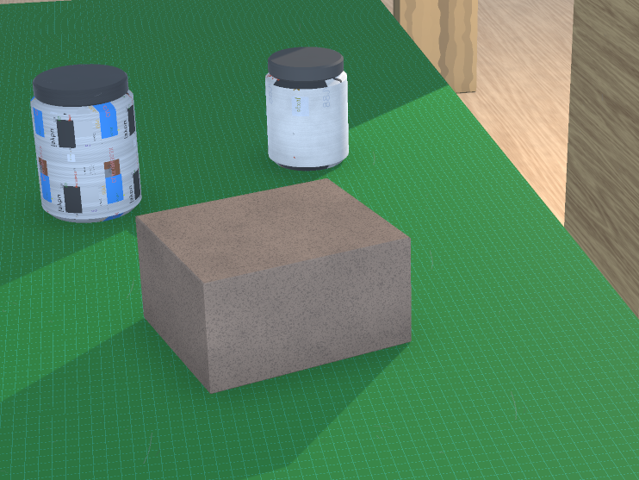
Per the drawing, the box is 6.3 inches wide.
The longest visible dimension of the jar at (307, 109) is 3.6 inches.
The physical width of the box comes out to 6.3 inches.
